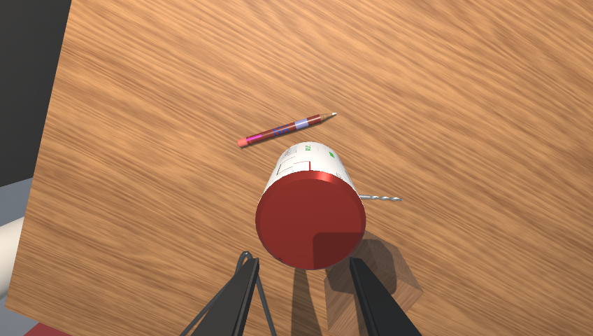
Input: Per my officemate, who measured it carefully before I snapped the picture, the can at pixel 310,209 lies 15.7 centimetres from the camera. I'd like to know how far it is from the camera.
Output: 15.7 centimetres.
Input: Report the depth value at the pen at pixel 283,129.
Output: Approximately 24.4 centimetres.
